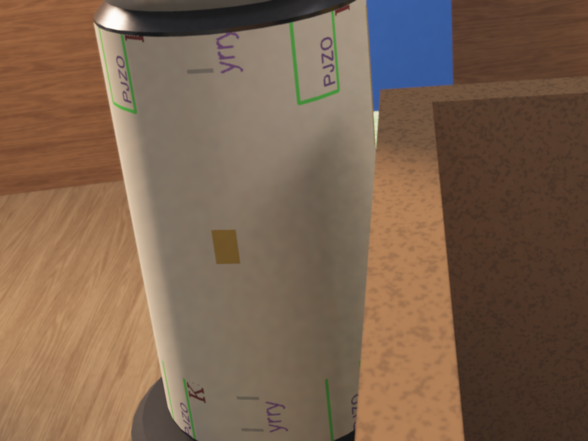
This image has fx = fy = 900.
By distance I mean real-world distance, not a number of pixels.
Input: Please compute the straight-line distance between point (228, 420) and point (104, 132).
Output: 248.1 cm.
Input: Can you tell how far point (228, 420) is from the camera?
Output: 23.4 cm.
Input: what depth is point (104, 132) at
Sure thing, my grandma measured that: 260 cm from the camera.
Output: 260 cm.
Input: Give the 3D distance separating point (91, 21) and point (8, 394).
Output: 116 cm.
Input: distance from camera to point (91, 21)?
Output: 246.4 cm.
